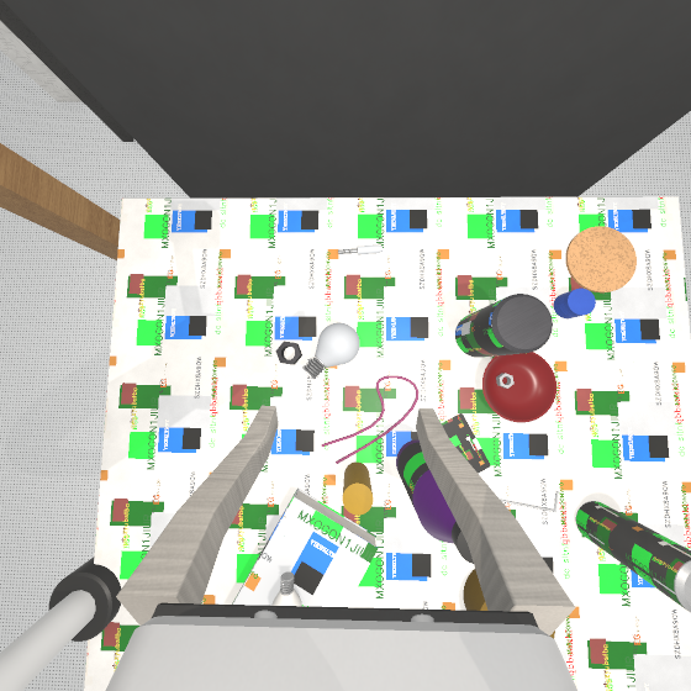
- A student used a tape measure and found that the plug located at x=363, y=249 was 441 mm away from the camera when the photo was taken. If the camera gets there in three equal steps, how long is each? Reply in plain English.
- That comes to 147 mm.
